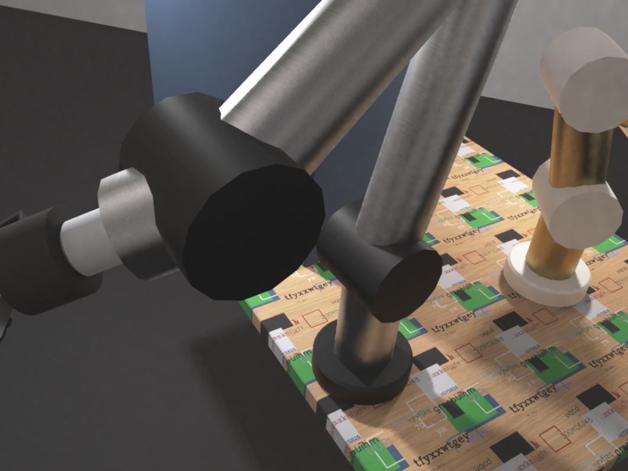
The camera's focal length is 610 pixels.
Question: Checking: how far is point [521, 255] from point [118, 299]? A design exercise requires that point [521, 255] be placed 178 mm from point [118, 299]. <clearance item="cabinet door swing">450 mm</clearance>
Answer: It comes to 1283 mm.

